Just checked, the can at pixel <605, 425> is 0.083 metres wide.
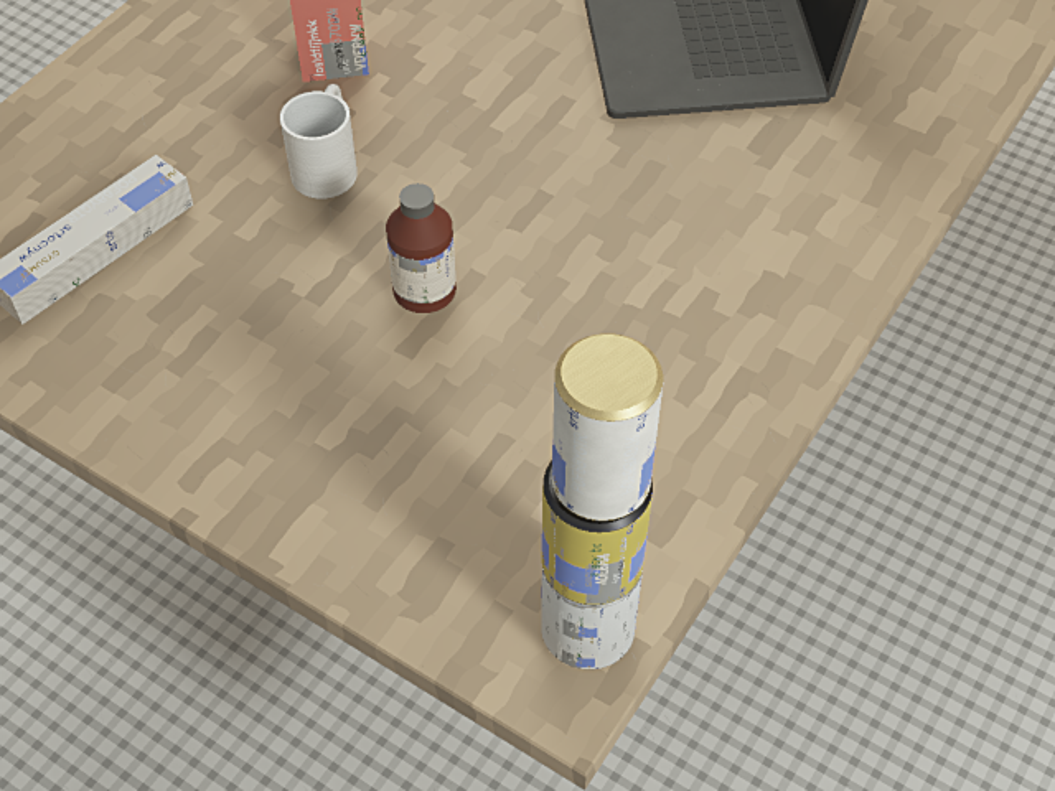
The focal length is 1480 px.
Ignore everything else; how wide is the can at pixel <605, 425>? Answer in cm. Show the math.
Physical span ≈ 8.3 cm (given)
Answer: 8.3 cm
